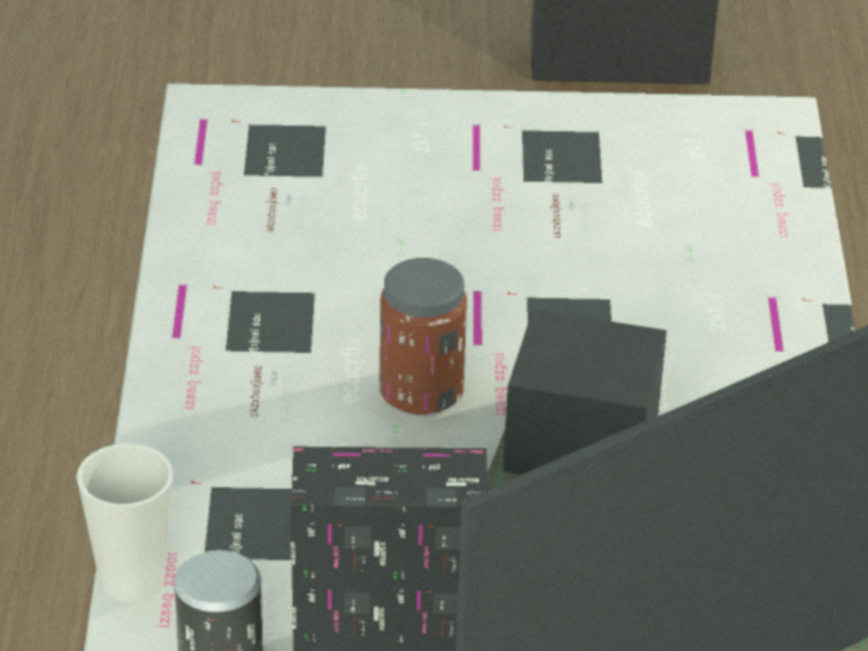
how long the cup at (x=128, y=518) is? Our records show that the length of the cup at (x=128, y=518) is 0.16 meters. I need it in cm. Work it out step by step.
Real size = 16.0 cm (from the question)
There's nothing to calculate: the length is 16.0 cm.
